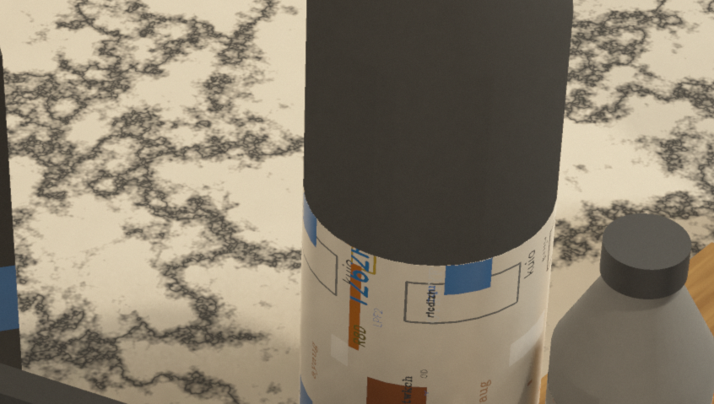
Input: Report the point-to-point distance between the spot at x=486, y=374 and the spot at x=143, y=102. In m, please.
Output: approx. 0.338 meters
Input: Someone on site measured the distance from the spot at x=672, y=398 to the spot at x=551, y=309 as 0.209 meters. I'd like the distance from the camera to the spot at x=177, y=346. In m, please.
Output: approx. 1.16 meters
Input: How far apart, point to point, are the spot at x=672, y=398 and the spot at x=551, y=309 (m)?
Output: 0.209 meters
